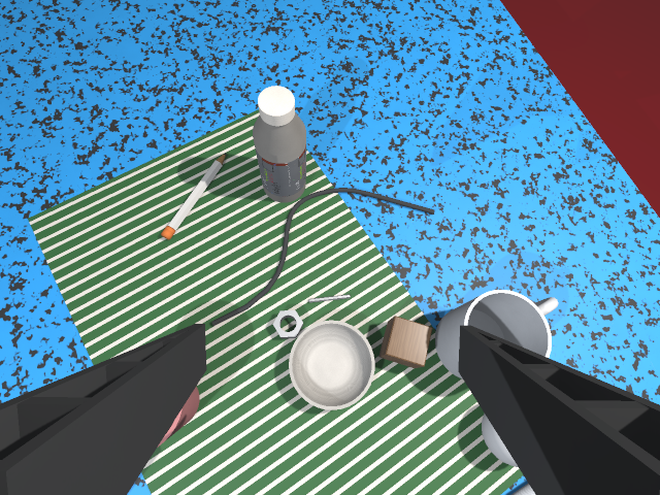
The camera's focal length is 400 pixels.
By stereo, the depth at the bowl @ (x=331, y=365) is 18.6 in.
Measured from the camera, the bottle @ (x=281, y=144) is 16.7 in away.
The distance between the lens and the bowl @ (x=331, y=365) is 18.6 in.
